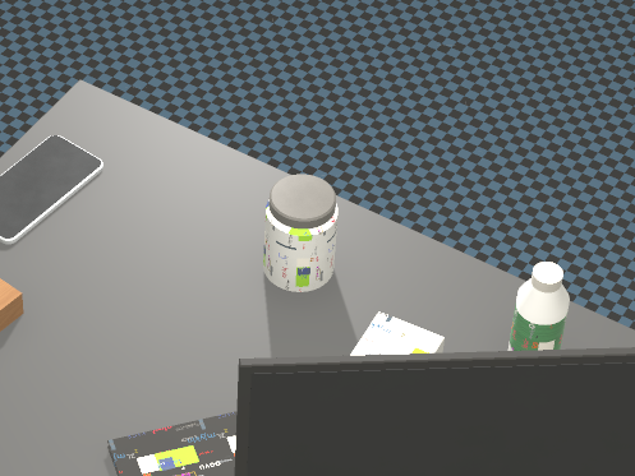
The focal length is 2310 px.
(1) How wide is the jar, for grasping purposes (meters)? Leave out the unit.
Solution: 0.07
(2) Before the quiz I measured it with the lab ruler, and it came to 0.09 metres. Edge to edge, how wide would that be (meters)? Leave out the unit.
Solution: 0.09
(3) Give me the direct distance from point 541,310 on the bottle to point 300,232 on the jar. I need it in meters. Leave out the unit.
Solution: 0.32
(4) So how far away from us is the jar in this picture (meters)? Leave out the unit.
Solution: 2.93
